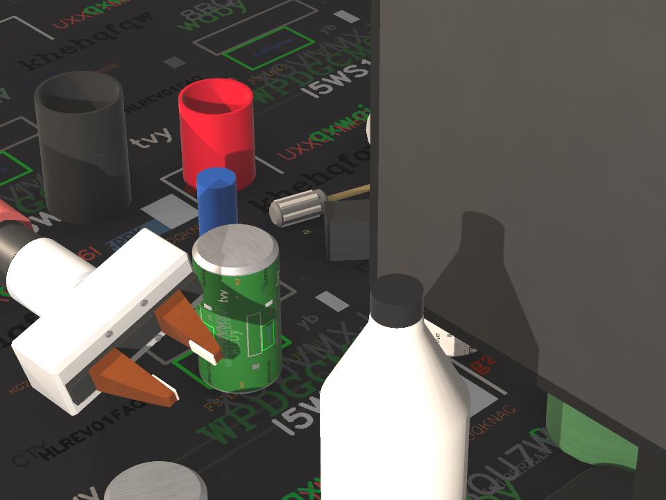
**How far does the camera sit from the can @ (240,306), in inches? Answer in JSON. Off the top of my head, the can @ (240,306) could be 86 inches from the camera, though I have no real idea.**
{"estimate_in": 54.1}

